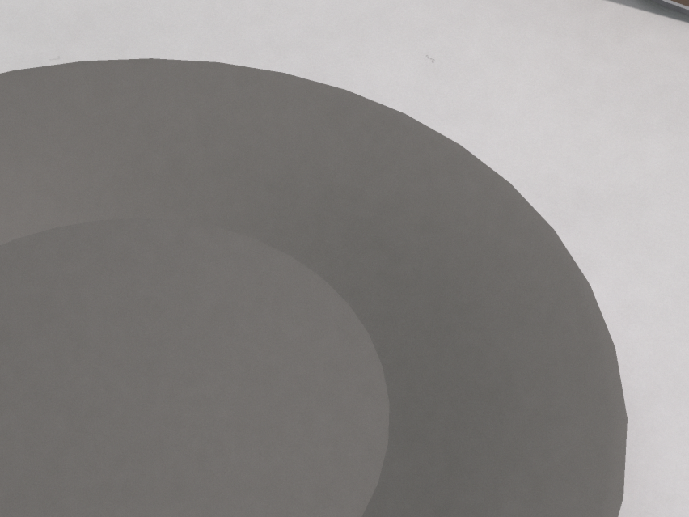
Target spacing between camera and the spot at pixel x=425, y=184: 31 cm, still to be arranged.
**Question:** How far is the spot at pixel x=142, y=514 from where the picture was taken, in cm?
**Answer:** 18.3 cm.

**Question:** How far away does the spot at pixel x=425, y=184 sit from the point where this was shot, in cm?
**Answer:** 23.1 cm.

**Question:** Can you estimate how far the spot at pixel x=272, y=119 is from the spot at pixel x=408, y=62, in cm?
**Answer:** 6.2 cm.

